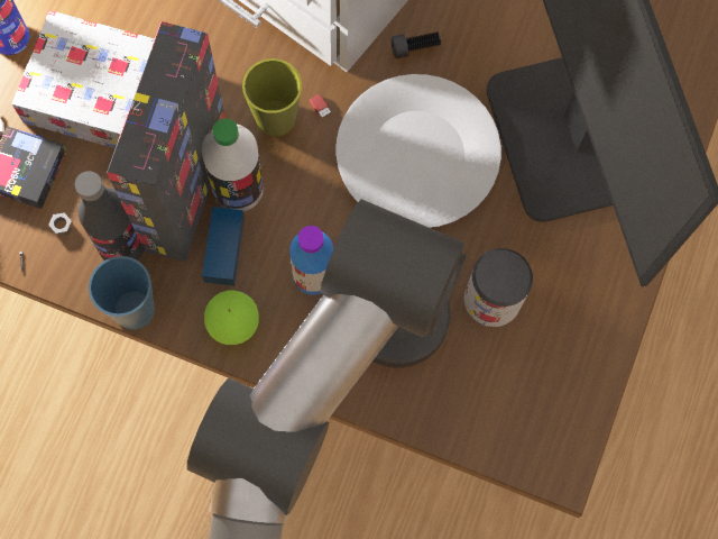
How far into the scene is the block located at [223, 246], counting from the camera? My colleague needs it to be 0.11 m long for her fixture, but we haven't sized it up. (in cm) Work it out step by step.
True size ≈ 9.7 cm
Endpoints: (218, 283), (228, 209)
Apparent size = √((228 − 218)² + (283 − 209)²) = 75 px
Focal length ≈ 1250 px
Distance = focal length × true size ÷ apparent size = 1250 × 9.7 ÷ 75 = 161.7 cm
